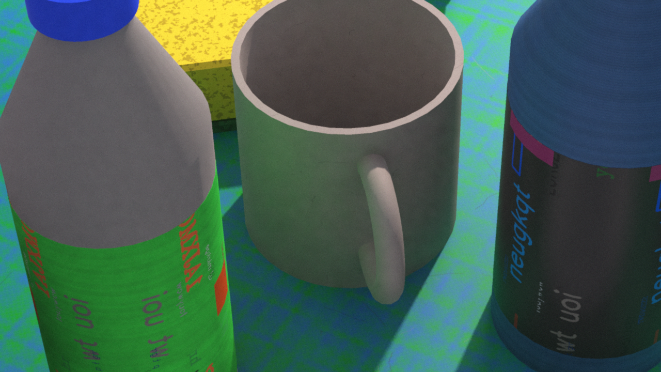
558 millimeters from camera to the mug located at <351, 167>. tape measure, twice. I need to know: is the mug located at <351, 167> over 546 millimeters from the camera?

yes

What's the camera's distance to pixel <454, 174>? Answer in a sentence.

The depth is 600 millimeters.

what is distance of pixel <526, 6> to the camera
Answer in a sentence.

It's 720 millimeters away.

